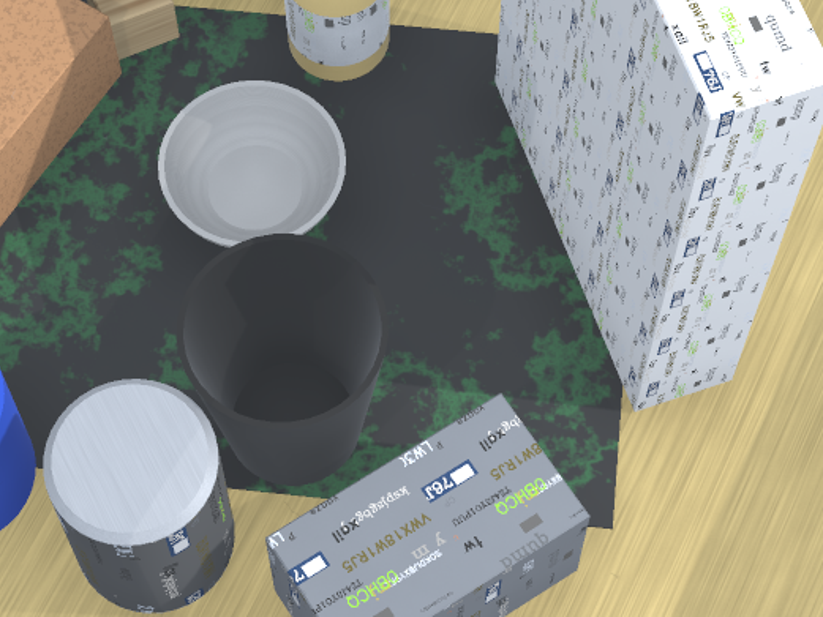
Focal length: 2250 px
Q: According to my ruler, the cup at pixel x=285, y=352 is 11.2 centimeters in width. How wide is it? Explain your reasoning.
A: Actual span ≈ 11.2 cm (from the question)
So the width is 11.2 cm.
